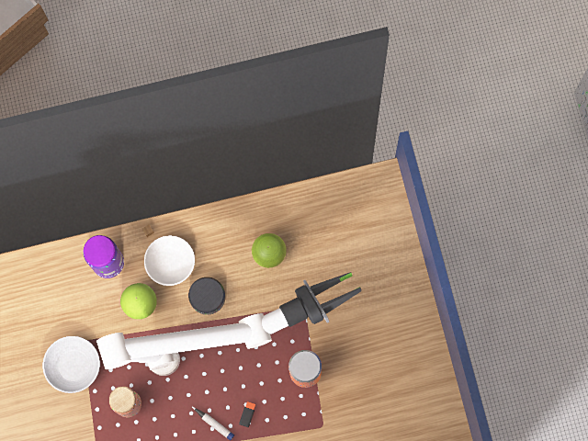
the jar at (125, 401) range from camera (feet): 11
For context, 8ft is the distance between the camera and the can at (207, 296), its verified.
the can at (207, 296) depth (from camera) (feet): 8
